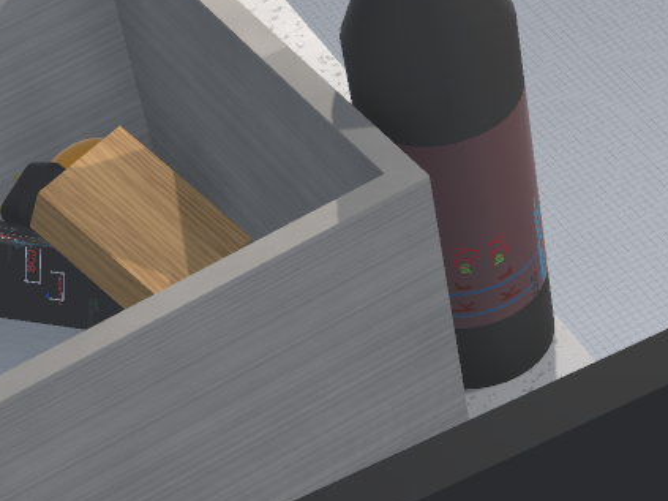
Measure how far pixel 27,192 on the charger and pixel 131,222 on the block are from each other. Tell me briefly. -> Estimated: 10.4 centimetres.
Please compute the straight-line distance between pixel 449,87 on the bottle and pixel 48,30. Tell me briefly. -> Approximately 27.9 centimetres.
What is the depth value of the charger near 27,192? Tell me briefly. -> The camera is 118.8 centimetres from the charger near 27,192.
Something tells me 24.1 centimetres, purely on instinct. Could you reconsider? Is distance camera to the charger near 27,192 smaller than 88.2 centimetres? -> no
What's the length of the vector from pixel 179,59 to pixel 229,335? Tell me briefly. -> Estimated: 23.6 centimetres.
